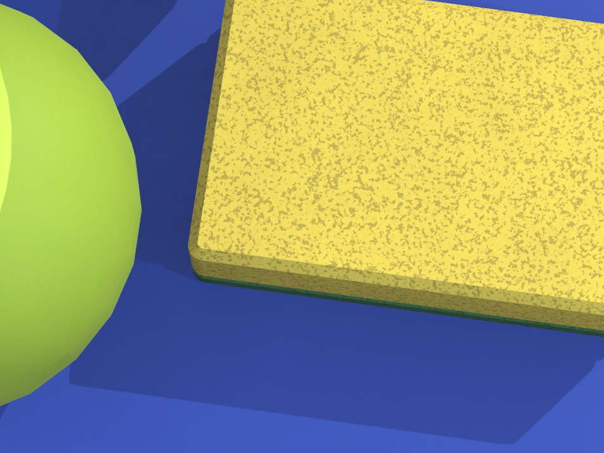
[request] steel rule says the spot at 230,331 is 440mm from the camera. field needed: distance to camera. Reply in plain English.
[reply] The camera sees the spot at 230,331 at a depth of 440mm.
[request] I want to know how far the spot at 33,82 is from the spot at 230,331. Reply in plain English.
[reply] Taking depth into account, the spot at 33,82 and the spot at 230,331 are 83mm apart.
